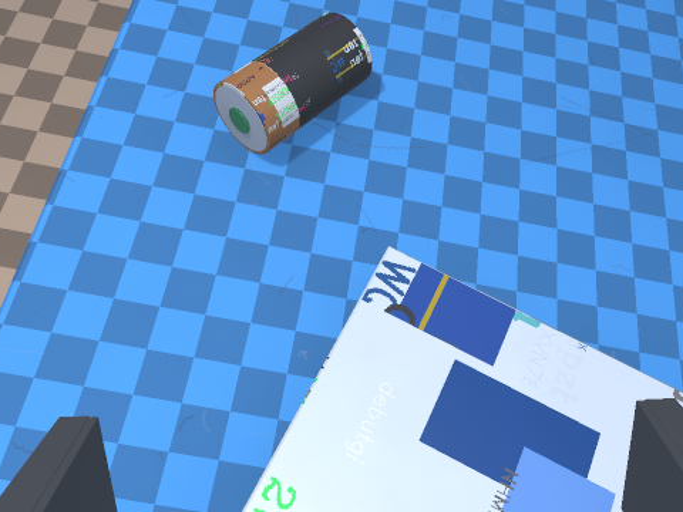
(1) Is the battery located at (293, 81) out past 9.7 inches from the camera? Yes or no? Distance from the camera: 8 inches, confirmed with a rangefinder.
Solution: No.
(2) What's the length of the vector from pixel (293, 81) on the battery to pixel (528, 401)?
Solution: Straight line: 4.4 inches.
